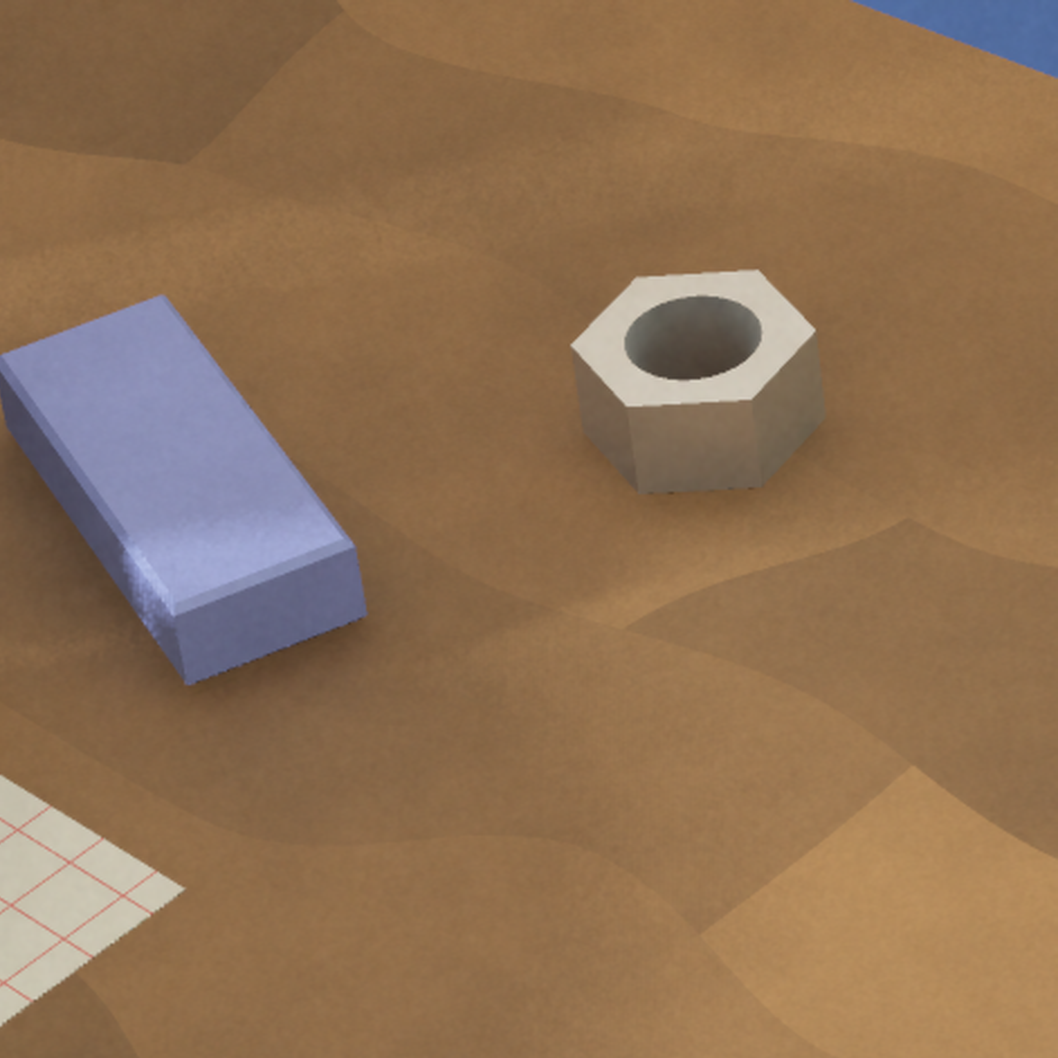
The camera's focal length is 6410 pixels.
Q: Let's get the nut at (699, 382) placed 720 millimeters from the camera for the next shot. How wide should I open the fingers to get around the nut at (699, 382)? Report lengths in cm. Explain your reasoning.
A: Distance ≈ 96.5 cm
Opposite edges: (578, 390), (820, 374)
Size in pixels = √((820 − 578)² + (390 − 374)²) = 243 px
Actual size = distance × size in pixels / focal length = 96.5 × 243 / 6410 = 3.7 cm
